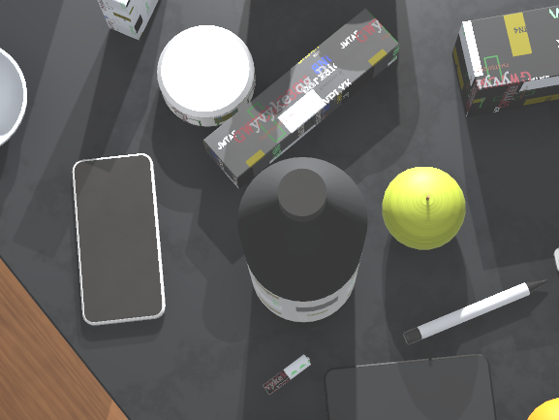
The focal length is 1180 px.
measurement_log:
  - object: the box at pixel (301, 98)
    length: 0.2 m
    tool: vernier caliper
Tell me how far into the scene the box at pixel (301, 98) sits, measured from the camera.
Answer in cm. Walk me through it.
Actual size ≈ 20.0 cm (as stated)
Endpoints: (219, 165), (384, 29)
Size in the image = √((384 - 219)² + (165 - 29)²) = 214 px
Depth = focal length × actual size / size in the image = 1180 × 20.0 / 214 = 110.3 cm
